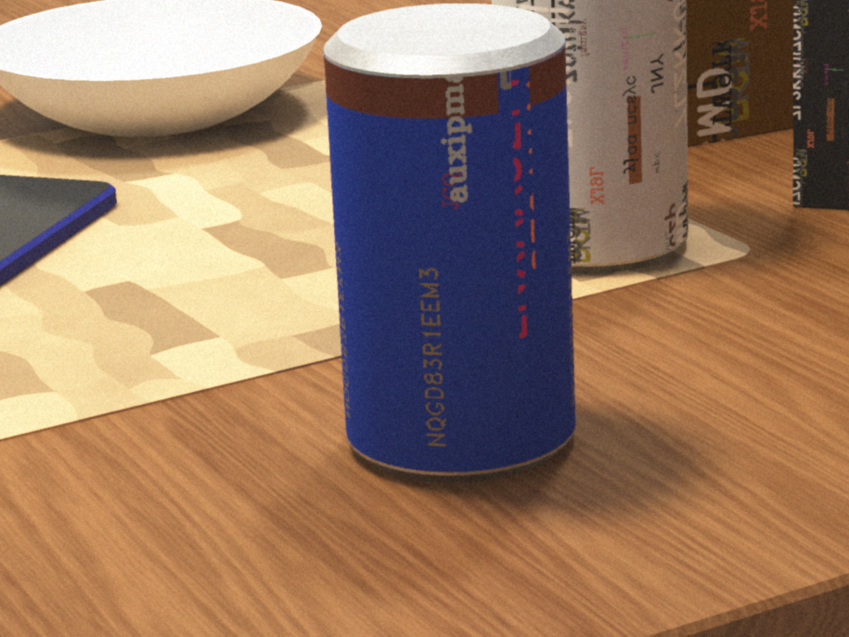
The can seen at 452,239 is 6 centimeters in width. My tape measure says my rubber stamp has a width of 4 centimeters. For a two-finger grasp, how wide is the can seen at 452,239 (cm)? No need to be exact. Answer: 6 centimeters
